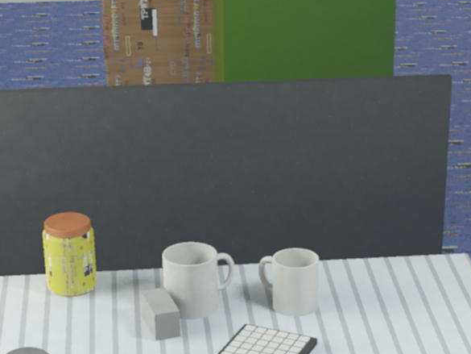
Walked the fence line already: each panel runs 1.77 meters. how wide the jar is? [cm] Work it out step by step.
Distance ~ 247.5 cm
Edge pixels: (45, 256), (94, 252)
Apparent span = sqrt((94 - 45)**2 + (256 - 252)**2) = 49 px
Focal length ~ 1450 px
Physical span = distance * apparent span / focal length = 247.5 * 49 / 1450 = 8.4 cm
